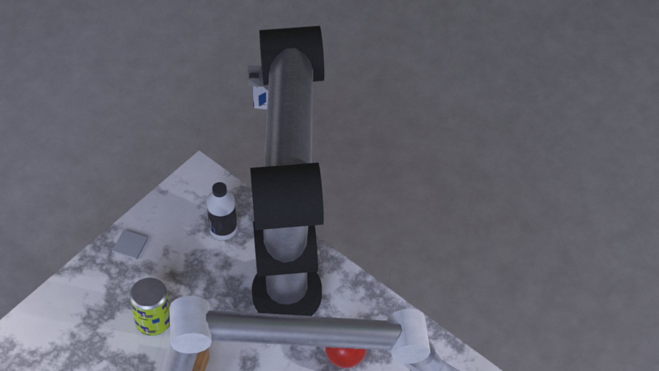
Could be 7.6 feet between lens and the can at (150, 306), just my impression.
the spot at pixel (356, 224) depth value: 12.8 feet
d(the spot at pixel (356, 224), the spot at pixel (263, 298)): 3.4 feet
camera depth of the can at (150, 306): 9.2 feet
